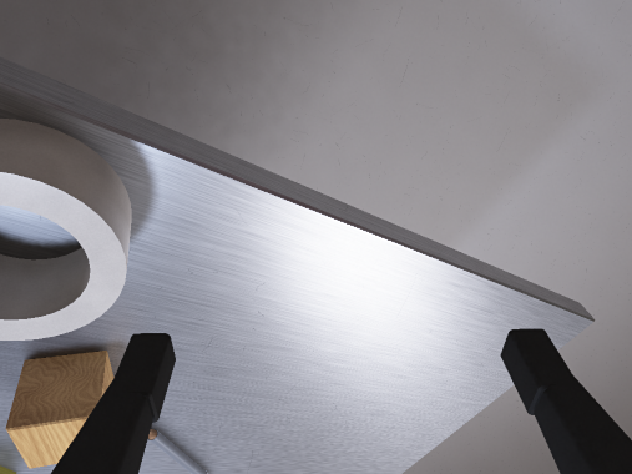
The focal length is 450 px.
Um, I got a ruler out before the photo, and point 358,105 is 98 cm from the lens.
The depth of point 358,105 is 98 cm.
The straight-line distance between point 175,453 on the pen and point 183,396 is 8.5 cm.
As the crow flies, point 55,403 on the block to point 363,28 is 81.9 cm.
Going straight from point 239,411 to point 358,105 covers 72.5 cm.
